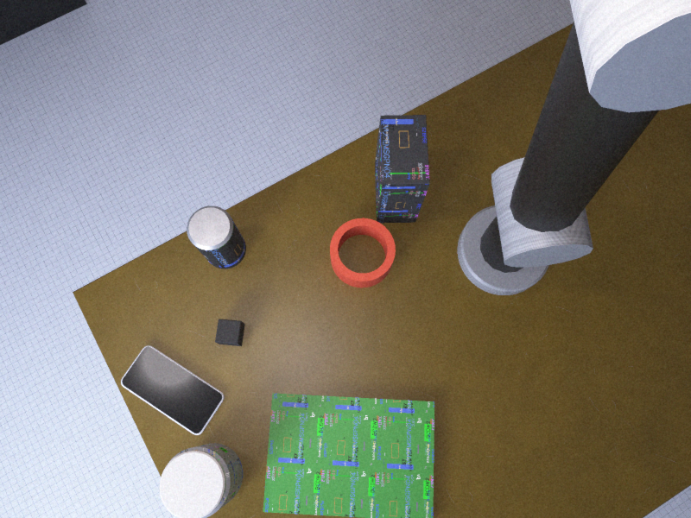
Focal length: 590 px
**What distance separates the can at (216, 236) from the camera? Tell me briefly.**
Roughly 826 millimetres.

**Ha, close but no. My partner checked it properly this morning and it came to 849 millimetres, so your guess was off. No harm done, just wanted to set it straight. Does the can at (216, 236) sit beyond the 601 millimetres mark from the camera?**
yes

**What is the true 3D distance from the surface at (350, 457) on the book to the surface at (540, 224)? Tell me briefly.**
Straight line: 444 millimetres.

